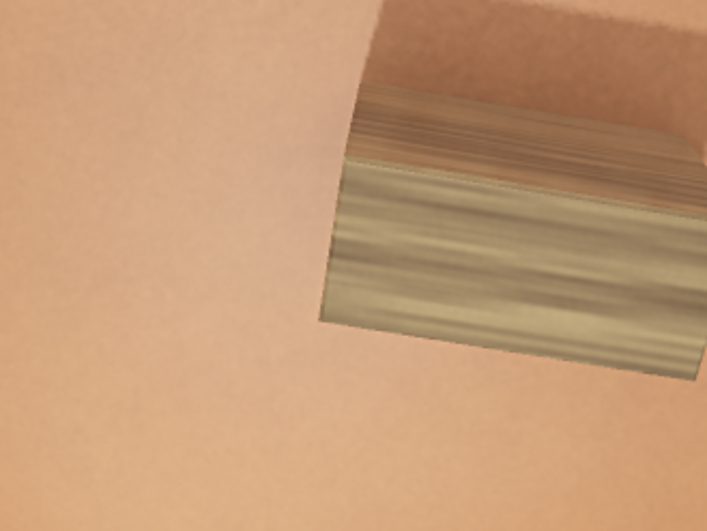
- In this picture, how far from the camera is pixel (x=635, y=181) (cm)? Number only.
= 17.9
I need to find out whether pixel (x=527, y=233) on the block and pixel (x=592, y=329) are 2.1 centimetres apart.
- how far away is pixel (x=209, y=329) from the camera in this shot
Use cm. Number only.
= 23.4
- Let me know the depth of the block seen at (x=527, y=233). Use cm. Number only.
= 17.1
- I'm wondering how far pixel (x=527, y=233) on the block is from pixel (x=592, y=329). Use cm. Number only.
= 2
